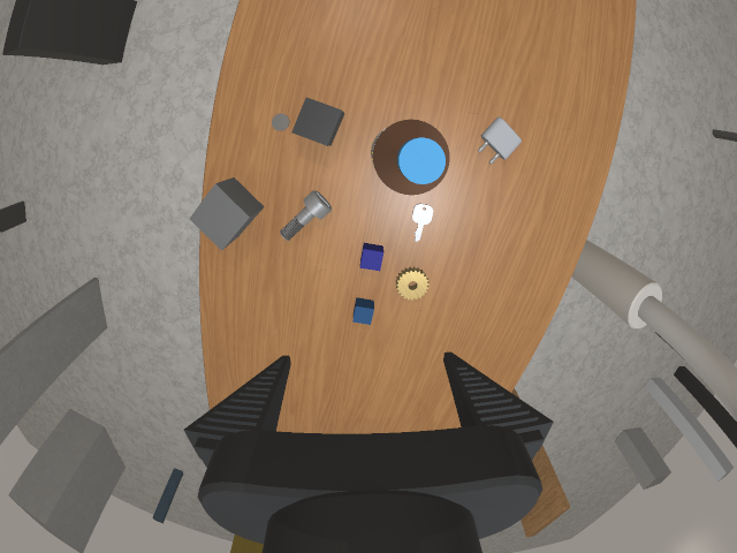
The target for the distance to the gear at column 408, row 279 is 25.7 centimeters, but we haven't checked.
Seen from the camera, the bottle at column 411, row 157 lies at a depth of 19 centimeters.
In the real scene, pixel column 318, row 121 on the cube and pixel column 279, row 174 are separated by 8.5 centimeters, point to point.
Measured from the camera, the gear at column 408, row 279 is 38.3 centimeters away.
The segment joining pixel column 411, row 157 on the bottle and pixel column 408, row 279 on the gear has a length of 20.9 centimeters.
